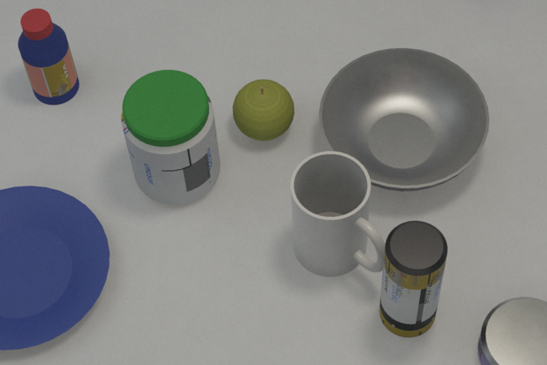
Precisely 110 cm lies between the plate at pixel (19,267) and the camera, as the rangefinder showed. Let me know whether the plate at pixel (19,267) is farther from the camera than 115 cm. No
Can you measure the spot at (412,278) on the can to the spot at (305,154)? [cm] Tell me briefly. It comes to 24 cm.
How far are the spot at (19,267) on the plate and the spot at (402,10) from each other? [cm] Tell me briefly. I get 46 cm.
